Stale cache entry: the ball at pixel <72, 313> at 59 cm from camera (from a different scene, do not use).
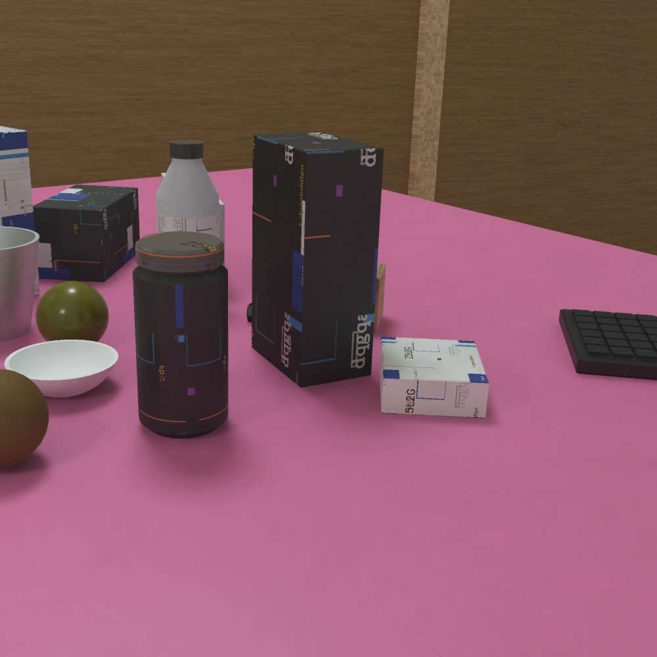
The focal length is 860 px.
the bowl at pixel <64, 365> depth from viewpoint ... 65.5 cm
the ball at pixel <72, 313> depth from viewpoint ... 66.9 cm
